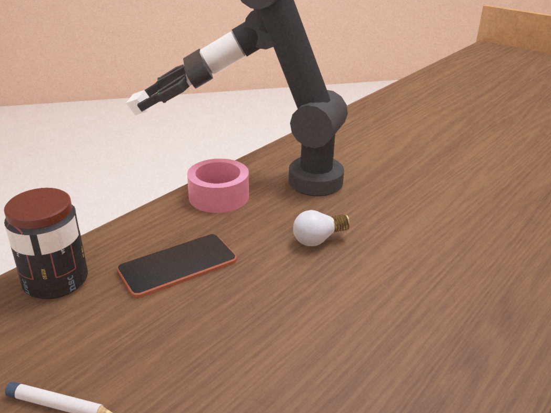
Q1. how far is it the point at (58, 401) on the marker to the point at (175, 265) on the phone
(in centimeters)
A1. About 25.5 cm.

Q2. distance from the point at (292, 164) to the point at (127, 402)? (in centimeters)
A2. About 52.7 cm.

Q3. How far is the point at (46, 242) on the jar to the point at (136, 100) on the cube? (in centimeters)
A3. About 45 cm.

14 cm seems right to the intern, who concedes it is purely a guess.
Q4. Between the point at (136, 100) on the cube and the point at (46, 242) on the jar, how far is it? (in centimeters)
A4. About 45 cm.

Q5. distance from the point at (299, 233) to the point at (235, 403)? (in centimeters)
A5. About 29 cm.

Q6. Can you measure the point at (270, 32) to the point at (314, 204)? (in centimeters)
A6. About 29.1 cm.

